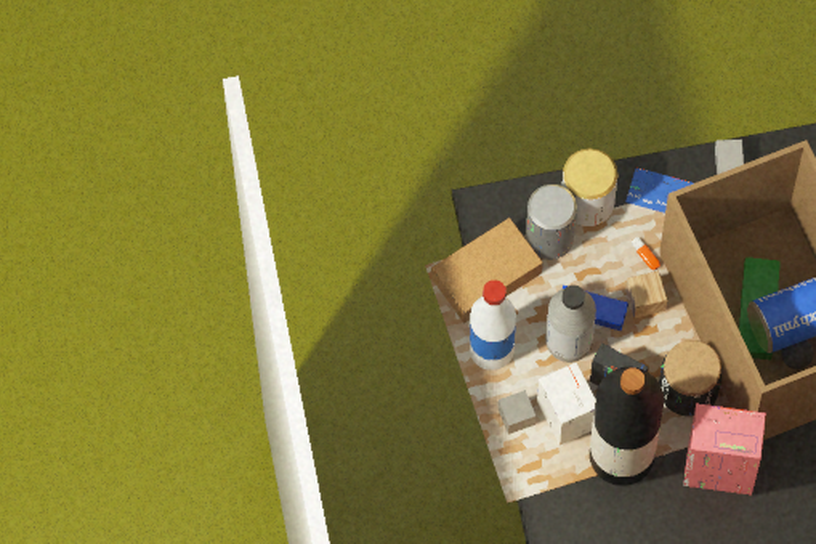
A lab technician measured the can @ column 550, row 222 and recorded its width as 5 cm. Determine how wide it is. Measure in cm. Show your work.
Physical size = 5.0 cm (your figure)
There's nothing to calculate: the width is 5.0 cm.
